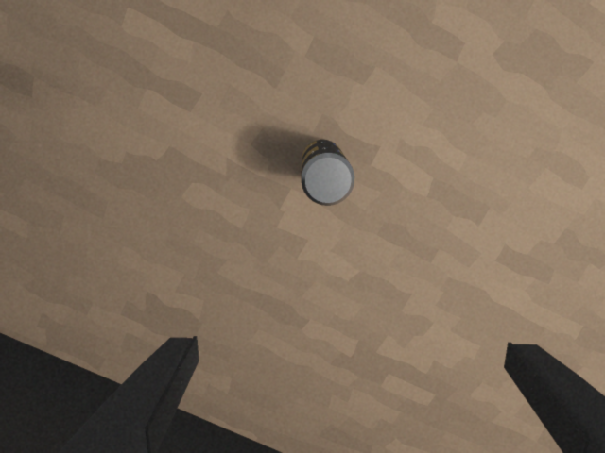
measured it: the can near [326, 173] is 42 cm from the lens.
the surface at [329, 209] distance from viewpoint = 58 cm
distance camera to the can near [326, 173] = 42 cm
